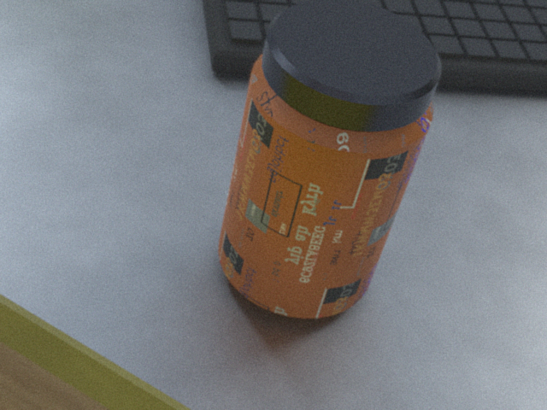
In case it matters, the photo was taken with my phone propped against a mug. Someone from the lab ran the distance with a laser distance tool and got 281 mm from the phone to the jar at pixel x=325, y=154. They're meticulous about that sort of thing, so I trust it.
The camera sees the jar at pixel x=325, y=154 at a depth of 281 mm.
